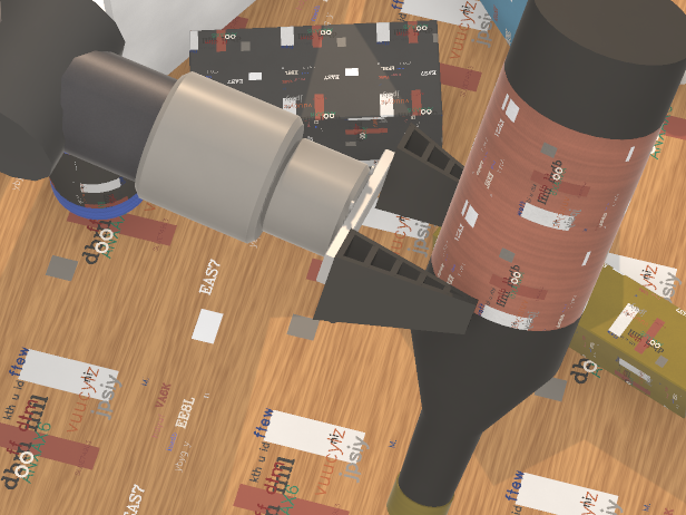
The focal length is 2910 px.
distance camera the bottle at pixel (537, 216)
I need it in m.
1.3 meters or so.
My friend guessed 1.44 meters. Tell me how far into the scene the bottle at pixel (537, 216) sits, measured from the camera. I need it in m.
Somewhere near 1.3 meters.
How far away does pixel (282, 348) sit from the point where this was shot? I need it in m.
Looks like 1.74 meters.
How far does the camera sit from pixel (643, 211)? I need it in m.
Depth: 1.77 meters.
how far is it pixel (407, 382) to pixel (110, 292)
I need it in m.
~0.19 meters
